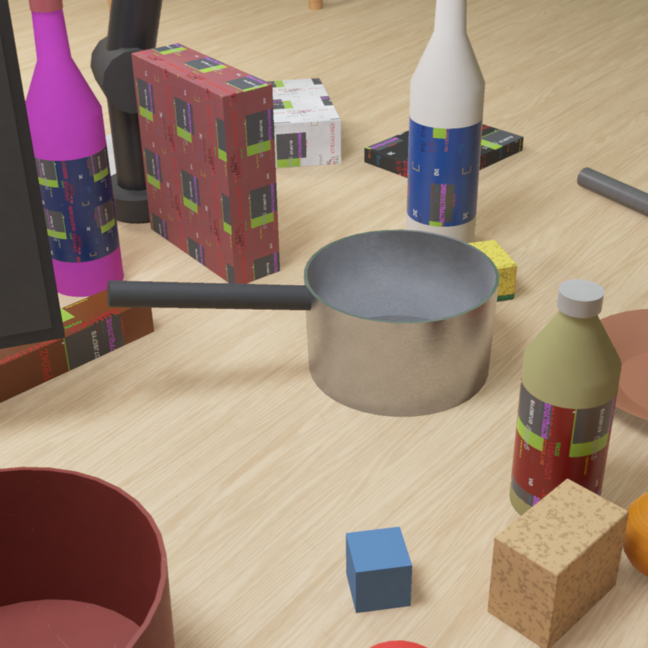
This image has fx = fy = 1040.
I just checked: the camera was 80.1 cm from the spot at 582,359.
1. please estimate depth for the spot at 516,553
75 cm
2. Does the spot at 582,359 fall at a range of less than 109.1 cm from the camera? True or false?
True
